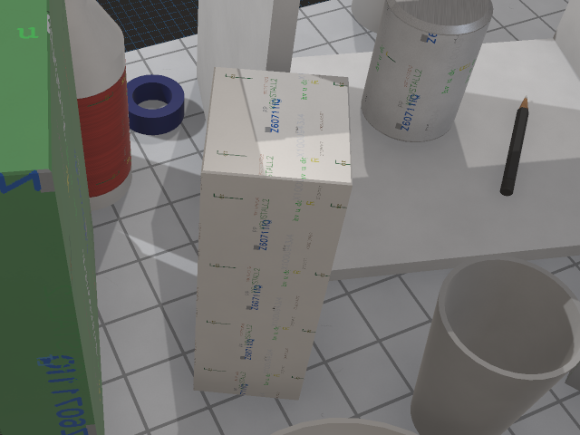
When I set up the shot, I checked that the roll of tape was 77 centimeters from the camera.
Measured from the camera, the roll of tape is 77 centimeters away.
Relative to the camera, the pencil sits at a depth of 71 centimeters.
